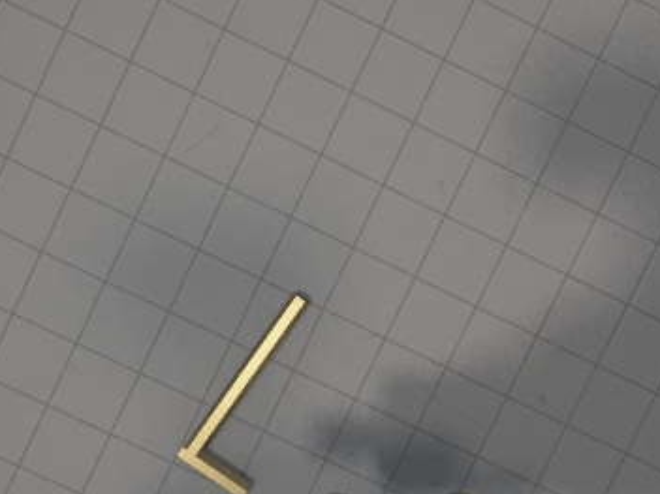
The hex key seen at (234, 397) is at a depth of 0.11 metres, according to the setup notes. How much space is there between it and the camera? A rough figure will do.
0.11 metres
